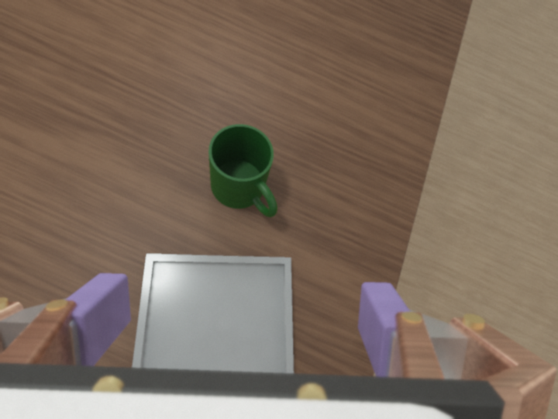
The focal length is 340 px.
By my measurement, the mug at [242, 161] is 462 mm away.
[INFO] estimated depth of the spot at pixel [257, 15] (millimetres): 567
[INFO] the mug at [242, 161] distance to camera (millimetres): 462
